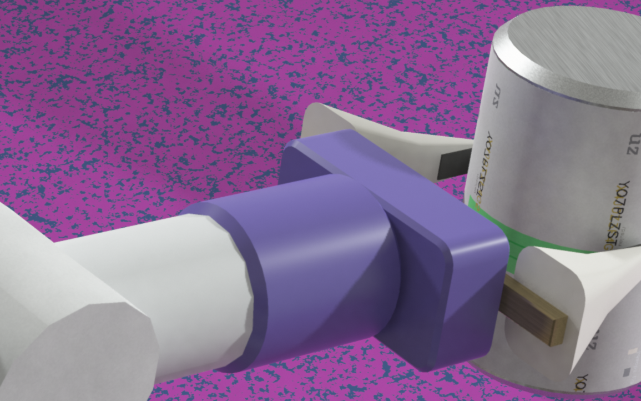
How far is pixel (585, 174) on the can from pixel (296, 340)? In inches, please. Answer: 4.4 inches
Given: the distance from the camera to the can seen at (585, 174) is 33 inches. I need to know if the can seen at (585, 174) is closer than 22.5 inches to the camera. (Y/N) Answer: N
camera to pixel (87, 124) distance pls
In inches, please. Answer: 108.8 inches
